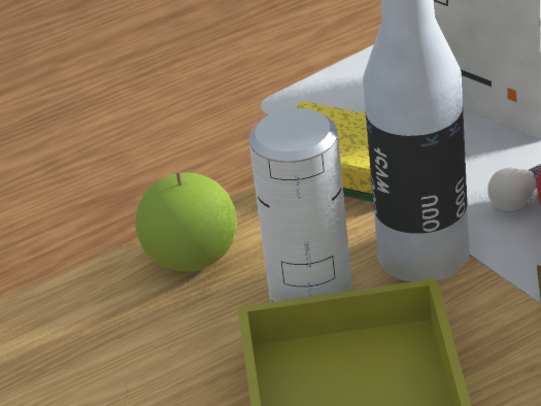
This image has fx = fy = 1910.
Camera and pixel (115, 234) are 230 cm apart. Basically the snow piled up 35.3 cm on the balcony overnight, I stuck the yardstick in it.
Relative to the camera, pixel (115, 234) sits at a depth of 230 cm.
